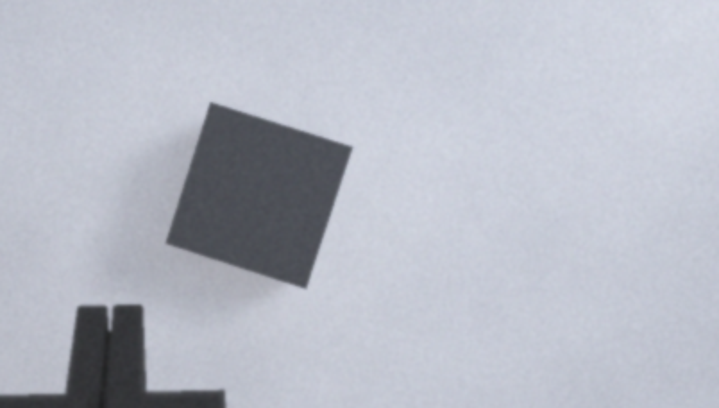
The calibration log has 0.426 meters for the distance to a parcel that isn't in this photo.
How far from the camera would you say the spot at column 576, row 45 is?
0.217 meters
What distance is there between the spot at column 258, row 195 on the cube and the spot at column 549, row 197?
0.071 meters
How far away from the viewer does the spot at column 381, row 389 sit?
0.213 meters
